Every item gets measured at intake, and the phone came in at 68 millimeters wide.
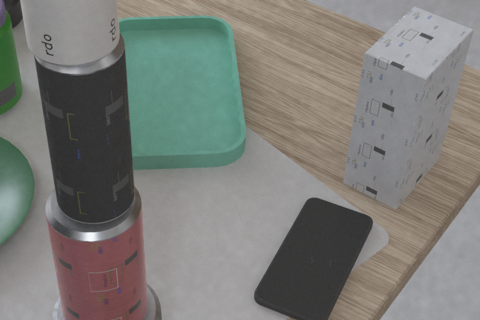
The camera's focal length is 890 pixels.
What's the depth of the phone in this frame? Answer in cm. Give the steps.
True size ≈ 6.8 cm, as given
Edge pixels: (281, 244), (348, 276)
Size in pixels = √((348 - 281)² + (276 - 244)²) = 74 px
Distance = focal length · true size / size in pixels = 890 · 6.8 / 74 = 81.8 cm
